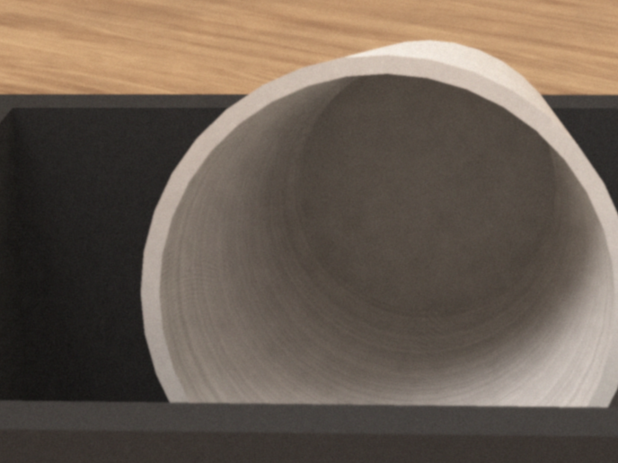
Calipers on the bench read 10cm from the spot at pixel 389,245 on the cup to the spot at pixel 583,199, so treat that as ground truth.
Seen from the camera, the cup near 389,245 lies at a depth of 70cm.
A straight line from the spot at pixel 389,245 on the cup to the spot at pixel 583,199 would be 10cm long.
